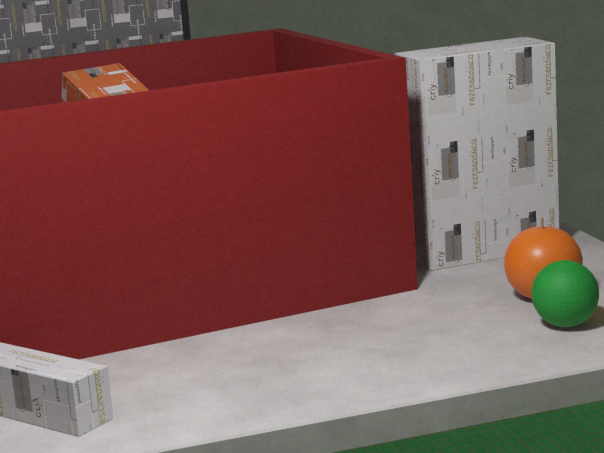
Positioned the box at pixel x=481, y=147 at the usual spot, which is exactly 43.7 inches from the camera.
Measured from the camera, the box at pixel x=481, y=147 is 43.7 inches away.
